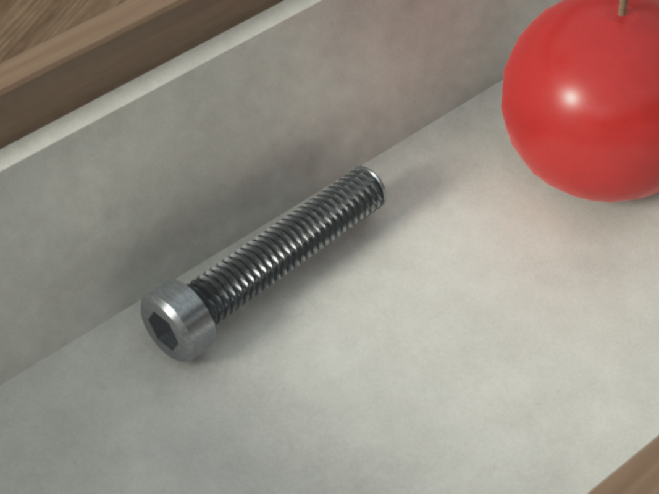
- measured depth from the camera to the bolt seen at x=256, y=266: 47.5 cm
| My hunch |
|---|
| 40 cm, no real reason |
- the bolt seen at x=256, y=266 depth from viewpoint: 47.5 cm
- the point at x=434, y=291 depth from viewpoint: 49.1 cm
